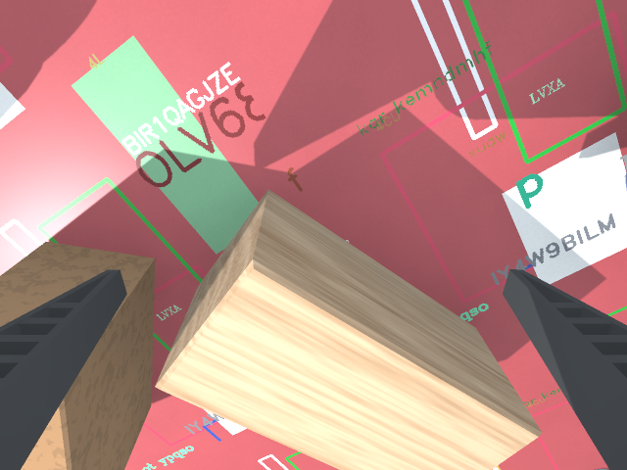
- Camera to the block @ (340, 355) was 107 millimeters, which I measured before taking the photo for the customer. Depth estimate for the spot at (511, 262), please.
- 161 millimeters.
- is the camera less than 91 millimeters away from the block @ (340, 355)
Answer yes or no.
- No.
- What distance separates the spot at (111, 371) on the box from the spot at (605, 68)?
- 194 millimeters.
